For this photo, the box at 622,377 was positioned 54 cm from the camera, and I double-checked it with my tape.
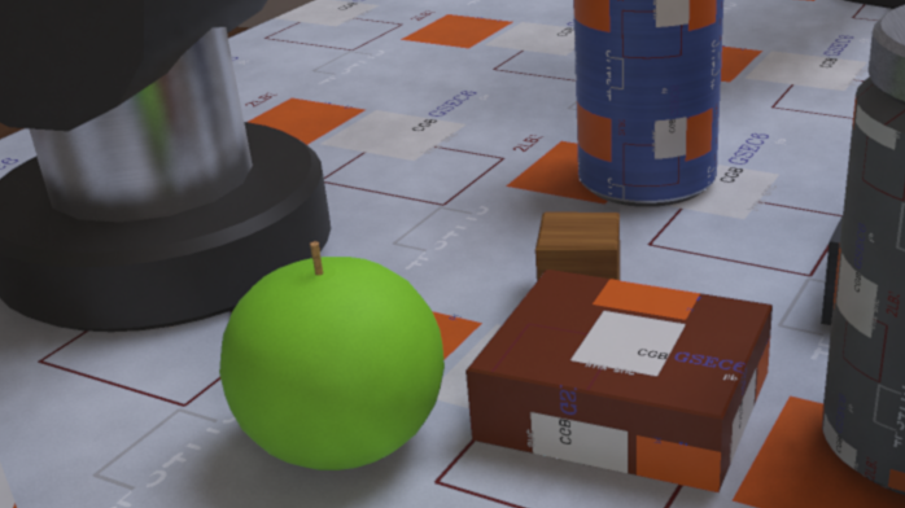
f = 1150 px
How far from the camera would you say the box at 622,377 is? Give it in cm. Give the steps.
Depth = 54.0 cm (your figure)
Answer: 54.0 cm
